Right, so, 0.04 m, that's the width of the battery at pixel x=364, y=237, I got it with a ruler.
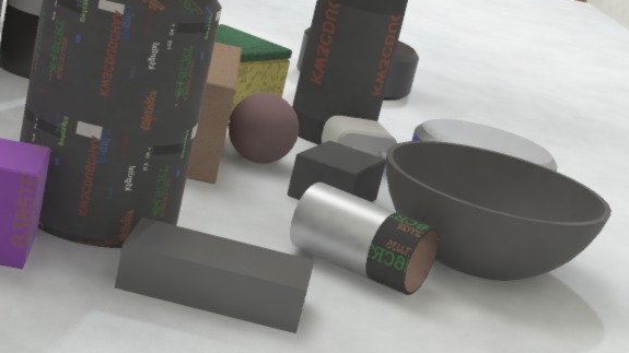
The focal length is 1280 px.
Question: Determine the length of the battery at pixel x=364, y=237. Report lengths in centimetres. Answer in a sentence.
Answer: It's 8.6 cm long.

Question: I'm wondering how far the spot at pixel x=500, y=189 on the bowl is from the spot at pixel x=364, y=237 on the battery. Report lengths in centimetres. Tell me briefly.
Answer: 17.7 cm

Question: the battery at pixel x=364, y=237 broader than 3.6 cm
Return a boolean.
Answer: True

